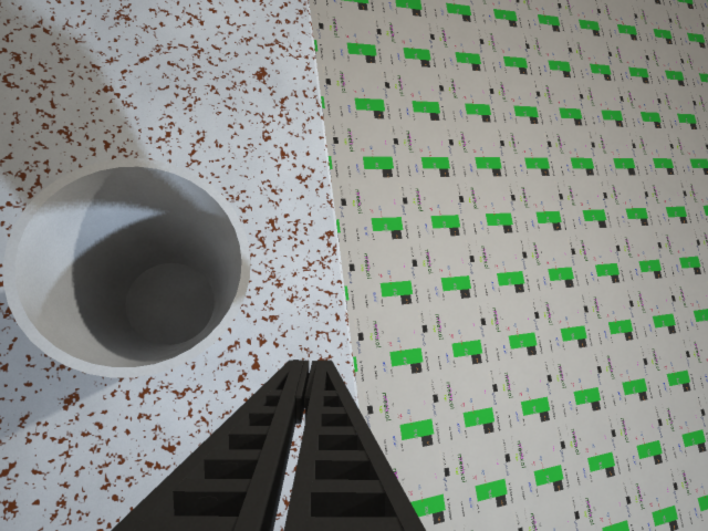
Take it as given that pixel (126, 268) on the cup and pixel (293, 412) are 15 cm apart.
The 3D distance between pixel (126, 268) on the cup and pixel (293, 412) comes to 15 cm.
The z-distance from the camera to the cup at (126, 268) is 21 cm.
